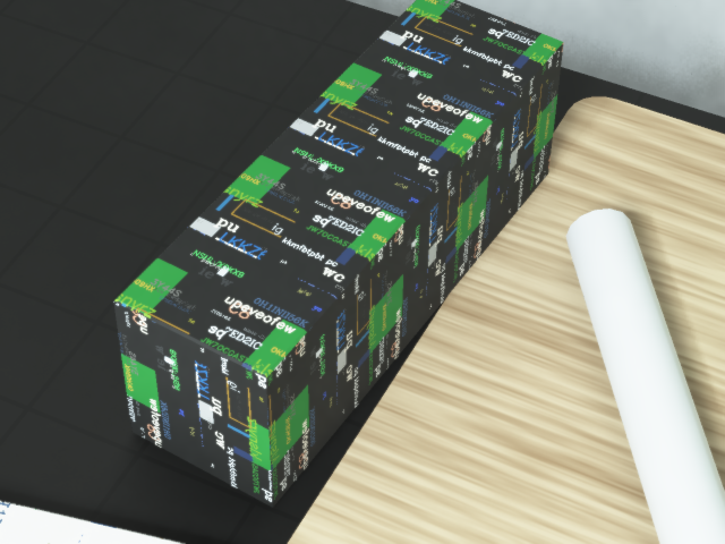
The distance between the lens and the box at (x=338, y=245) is 56.4 cm.
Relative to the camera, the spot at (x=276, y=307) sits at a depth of 54.5 cm.
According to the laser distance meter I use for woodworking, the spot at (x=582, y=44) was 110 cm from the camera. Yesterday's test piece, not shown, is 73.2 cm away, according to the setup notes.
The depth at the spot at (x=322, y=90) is 71.2 cm.
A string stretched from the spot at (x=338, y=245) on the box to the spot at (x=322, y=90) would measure 16.9 cm.
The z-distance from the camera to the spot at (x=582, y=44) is 110 cm.
